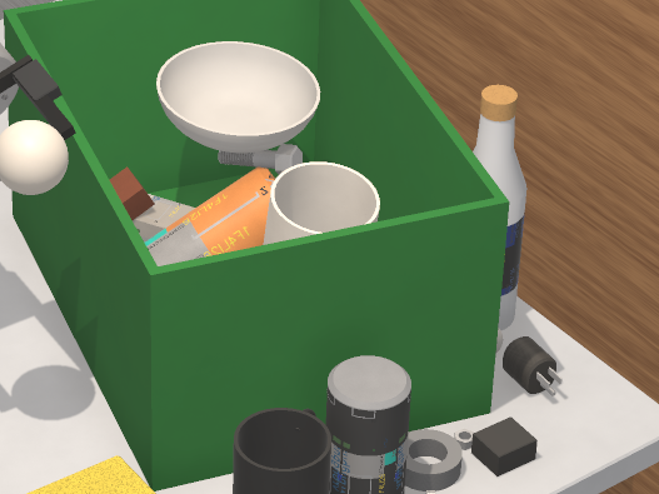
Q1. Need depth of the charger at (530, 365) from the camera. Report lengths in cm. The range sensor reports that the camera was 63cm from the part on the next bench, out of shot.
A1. 232cm

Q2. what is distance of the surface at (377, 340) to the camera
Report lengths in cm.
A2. 222cm

